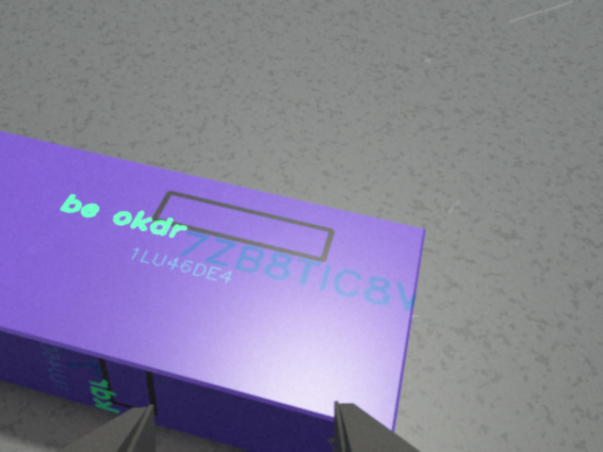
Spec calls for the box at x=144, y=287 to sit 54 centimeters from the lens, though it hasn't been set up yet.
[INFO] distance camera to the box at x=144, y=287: 17.7 centimeters
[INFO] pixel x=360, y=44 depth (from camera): 33.2 centimeters
